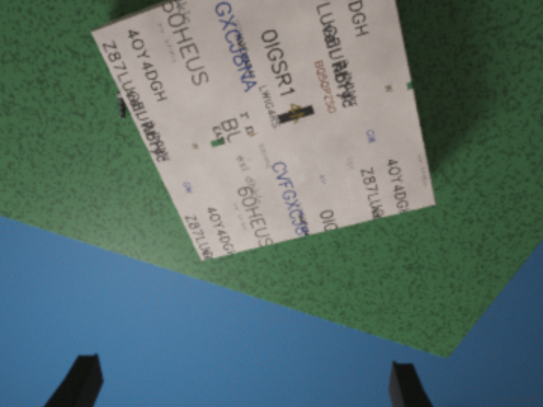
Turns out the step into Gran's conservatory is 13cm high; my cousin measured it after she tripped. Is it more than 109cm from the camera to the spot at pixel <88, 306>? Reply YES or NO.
YES.
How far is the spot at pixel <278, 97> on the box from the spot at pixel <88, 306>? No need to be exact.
About 157cm.
